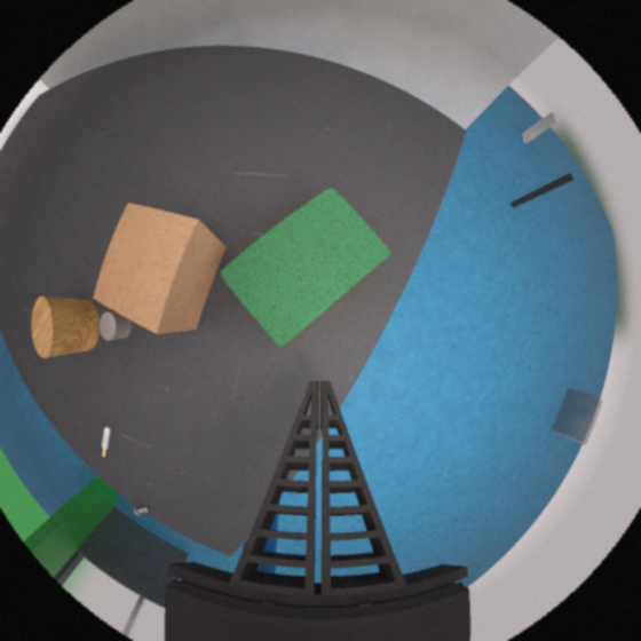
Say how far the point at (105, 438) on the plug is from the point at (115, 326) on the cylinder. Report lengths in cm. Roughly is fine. 14
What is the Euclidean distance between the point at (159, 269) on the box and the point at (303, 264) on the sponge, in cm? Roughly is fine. 9
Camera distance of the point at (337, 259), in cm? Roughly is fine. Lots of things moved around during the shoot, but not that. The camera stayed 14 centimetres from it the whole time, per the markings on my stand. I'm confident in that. 14
